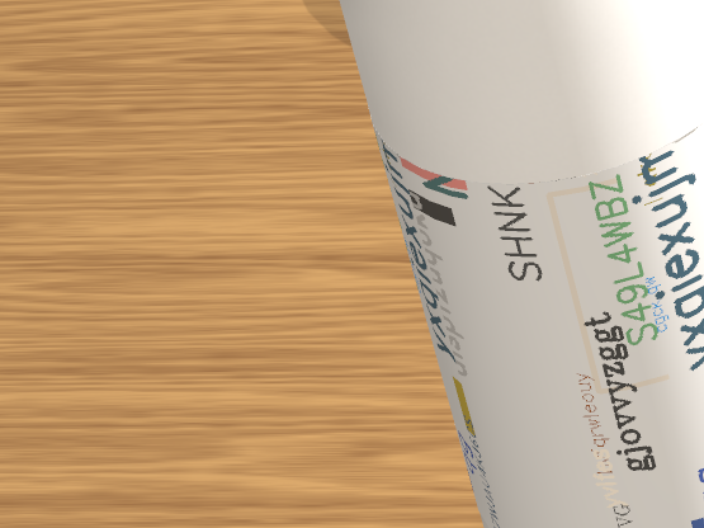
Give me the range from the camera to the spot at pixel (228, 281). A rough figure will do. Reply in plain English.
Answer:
I'd say 100 centimetres.
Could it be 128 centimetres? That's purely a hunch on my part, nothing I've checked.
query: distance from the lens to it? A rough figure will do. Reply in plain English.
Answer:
That's 100 centimetres.
